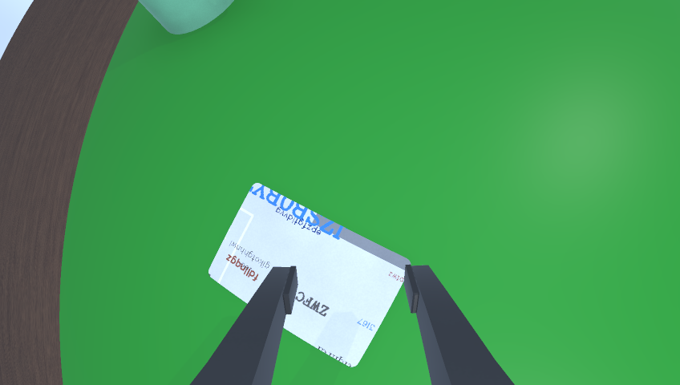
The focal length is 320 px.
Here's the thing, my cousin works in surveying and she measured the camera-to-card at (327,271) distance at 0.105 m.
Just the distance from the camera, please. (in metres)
0.105 m
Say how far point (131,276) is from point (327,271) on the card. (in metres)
Approx. 0.092 m
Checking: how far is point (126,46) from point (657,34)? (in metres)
Approx. 0.32 m
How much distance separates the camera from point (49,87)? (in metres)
Approx. 1.043 m
